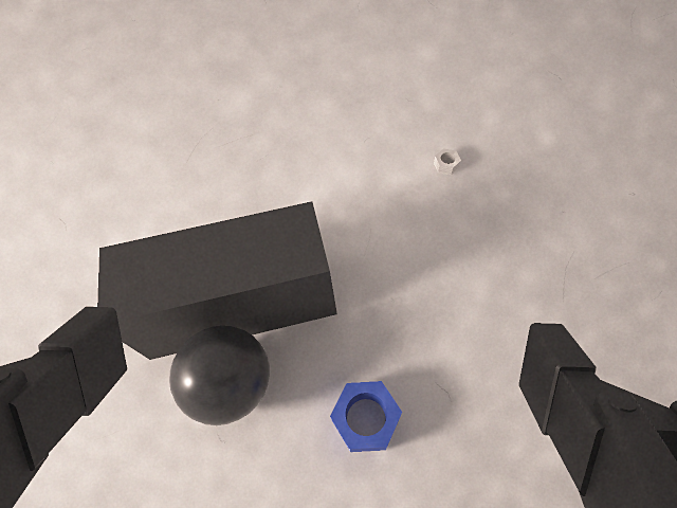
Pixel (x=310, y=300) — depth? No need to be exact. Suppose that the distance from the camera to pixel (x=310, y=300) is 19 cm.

19 cm

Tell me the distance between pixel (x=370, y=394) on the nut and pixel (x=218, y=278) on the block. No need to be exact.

about 8 cm

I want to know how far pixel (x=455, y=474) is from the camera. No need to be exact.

about 18 cm

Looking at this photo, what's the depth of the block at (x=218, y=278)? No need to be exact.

about 17 cm

